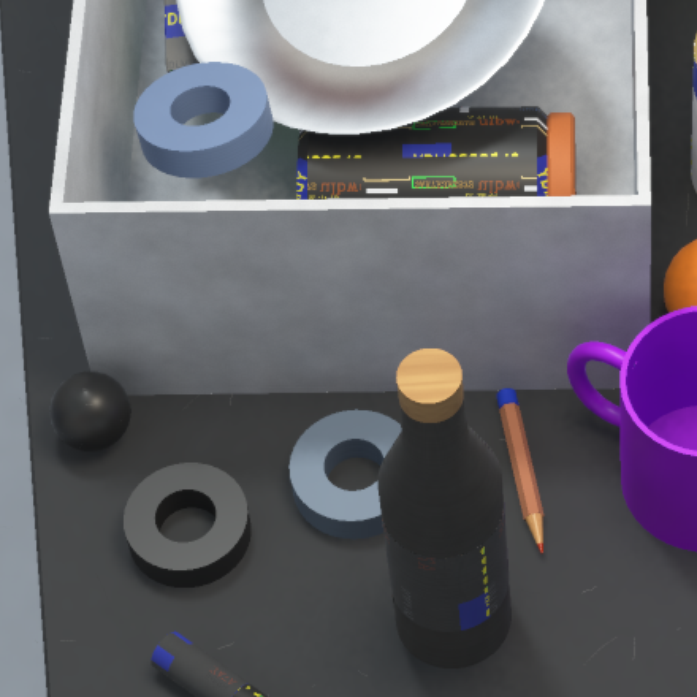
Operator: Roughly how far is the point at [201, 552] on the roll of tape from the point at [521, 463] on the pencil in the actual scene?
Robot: 0.17 m.
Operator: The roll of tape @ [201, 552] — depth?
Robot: 1.6 m.
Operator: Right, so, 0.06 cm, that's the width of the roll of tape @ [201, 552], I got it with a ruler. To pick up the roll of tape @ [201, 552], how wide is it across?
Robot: It looks closer to 0.06 m, so I'd double-check that 0.06 cm.
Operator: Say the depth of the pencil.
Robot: 1.65 m.
